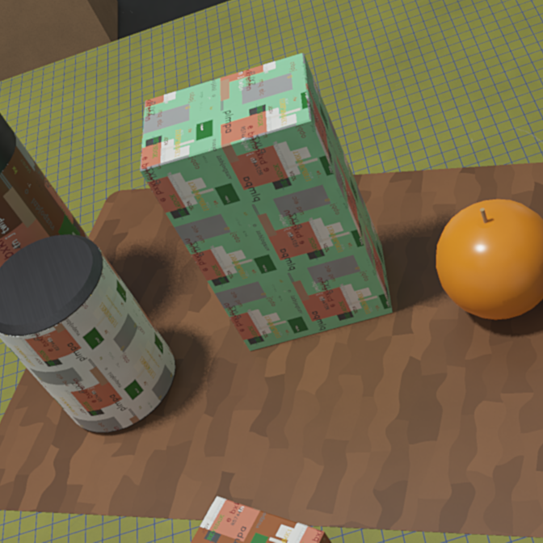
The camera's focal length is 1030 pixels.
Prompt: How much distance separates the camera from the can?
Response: 22.8 inches

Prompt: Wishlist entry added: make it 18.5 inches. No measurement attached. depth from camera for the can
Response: 22.8 inches

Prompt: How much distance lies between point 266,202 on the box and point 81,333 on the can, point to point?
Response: 5 inches

